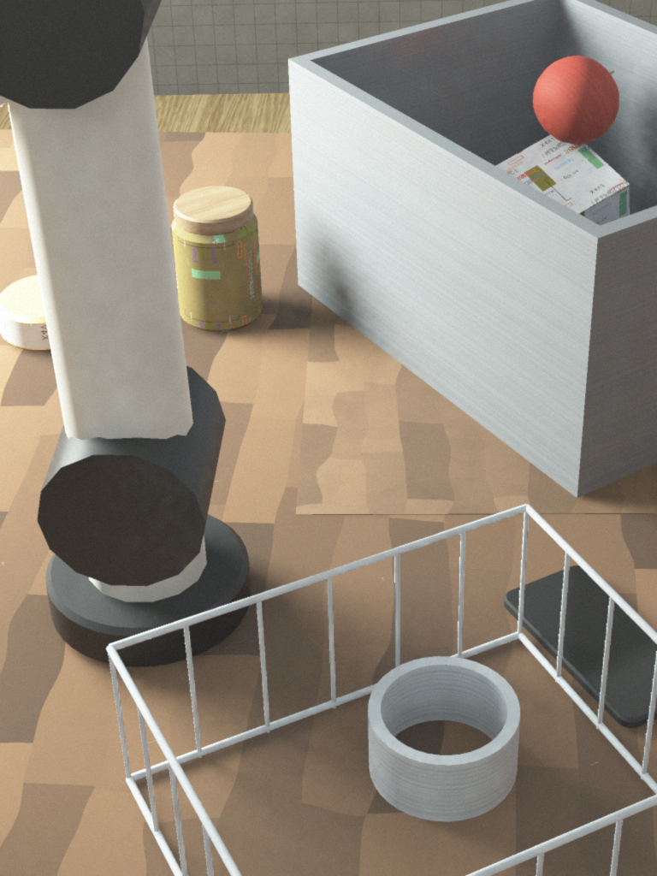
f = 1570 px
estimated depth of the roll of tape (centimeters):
90.7
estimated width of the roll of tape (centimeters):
8.8
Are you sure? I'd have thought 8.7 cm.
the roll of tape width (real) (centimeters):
8.8
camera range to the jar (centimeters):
134.7
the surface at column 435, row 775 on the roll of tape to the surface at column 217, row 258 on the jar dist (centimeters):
58.3
